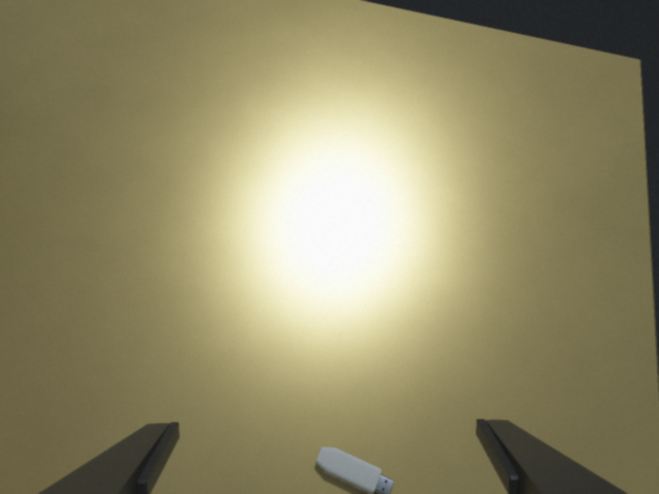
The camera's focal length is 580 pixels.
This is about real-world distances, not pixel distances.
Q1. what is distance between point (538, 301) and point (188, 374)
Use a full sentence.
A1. Between point (538, 301) and point (188, 374), the distance is 19.3 cm.

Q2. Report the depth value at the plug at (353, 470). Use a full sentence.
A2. The z-distance from the camera to the plug at (353, 470) is 26.7 cm.

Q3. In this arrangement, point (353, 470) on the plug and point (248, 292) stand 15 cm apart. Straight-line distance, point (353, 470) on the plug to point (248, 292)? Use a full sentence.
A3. Point (353, 470) on the plug and point (248, 292) are 15 cm apart.

